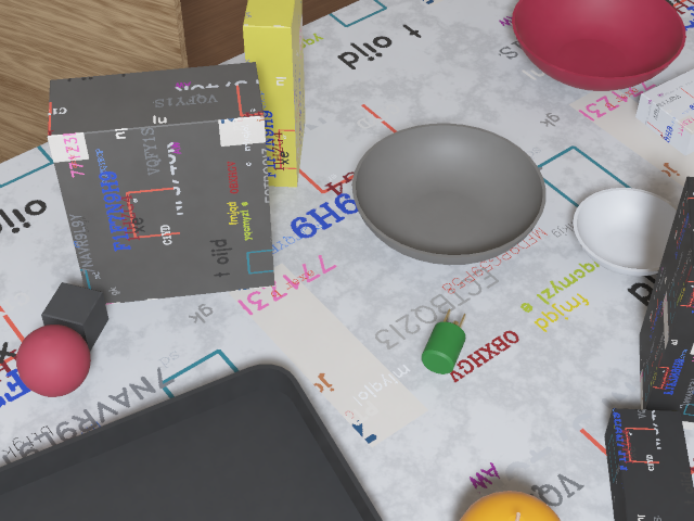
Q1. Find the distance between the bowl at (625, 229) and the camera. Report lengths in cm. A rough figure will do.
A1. 101 cm

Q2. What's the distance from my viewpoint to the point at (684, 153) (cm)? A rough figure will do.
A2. 107 cm

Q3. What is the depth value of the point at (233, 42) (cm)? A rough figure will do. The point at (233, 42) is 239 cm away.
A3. 239 cm

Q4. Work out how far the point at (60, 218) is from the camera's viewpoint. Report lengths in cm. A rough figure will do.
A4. 99 cm

